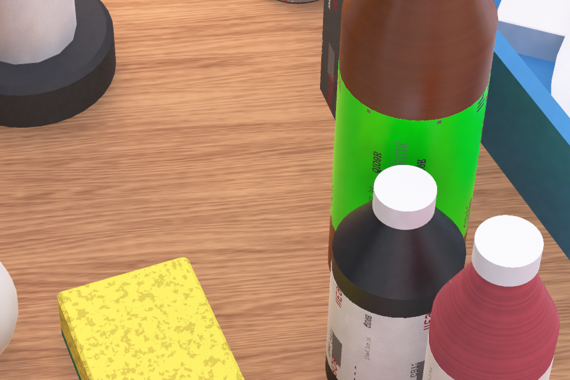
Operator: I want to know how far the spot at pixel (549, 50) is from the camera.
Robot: ~1070 mm.
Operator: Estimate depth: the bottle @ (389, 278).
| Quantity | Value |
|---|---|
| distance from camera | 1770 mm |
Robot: 1770 mm.
